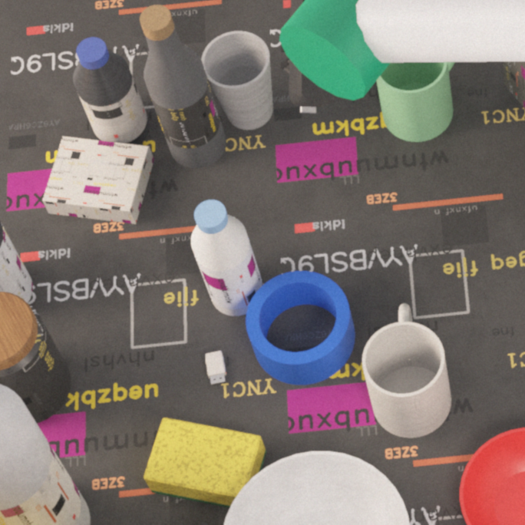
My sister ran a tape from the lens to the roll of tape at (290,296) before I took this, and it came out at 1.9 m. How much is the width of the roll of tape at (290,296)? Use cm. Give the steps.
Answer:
Distance from the camera = 190.0 cm (given)
Edges: (252, 344), (349, 311)
Apparent size = √((349 − 252)² + (344 − 311)²) = 102 px
Focal length ≈ 1960 px
Real size = distance from the camera × apparent size / focal length = 190.0 × 102 / 1960 = 9.9 cm
